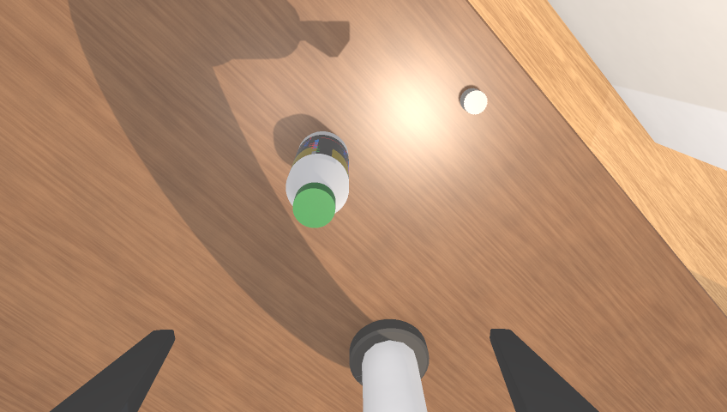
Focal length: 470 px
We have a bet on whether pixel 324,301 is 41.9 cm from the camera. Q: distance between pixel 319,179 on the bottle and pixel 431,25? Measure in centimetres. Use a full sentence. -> Measured in 3D, the distance from pixel 319,179 on the bottle to pixel 431,25 is 18.4 cm.
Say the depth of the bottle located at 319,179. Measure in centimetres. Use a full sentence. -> The distance between the lens and the bottle located at 319,179 is 34.3 cm.
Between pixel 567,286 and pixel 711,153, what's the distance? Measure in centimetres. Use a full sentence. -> The distance from pixel 567,286 to pixel 711,153 is 86.1 cm.
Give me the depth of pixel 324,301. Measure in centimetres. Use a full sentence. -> Pixel 324,301 sits 51.7 cm from the camera.
